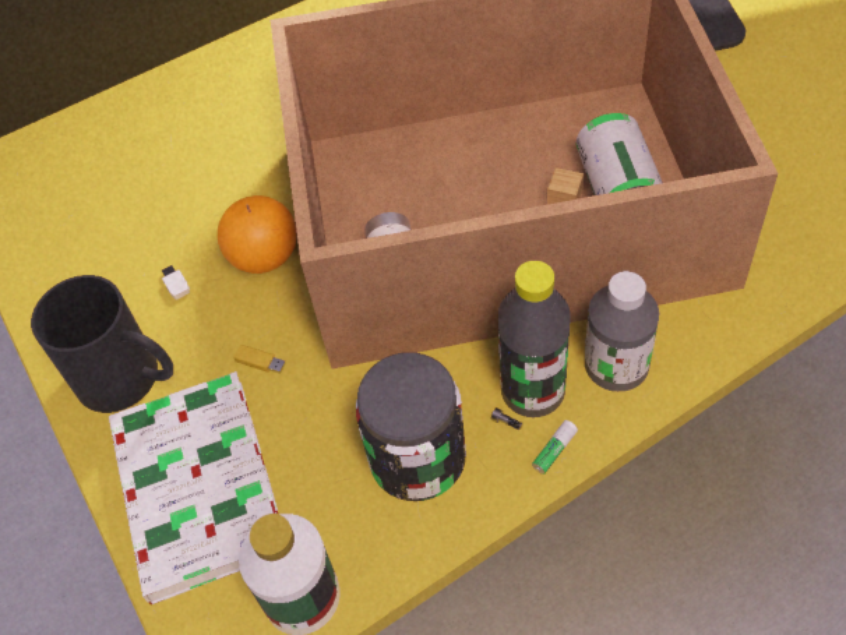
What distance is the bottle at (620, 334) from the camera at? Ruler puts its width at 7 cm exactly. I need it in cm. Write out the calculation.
Real size = 7.0 cm, as given
Edges: (586, 328), (654, 335)
Size in the image = sqrt((654 - 586)^2 + (335 - 328)^2) = 68 px
Focal length ≈ 1040 px
Distance from the camera = focal length * real size / size in the image = 1040 * 7.0 / 68 = 107.1 cm
